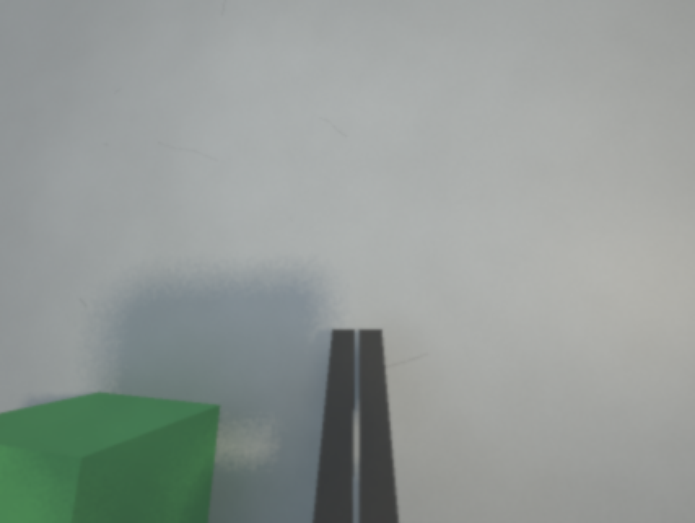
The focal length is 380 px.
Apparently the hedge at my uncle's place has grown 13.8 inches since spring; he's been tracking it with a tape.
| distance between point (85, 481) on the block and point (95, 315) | 2.4 inches |
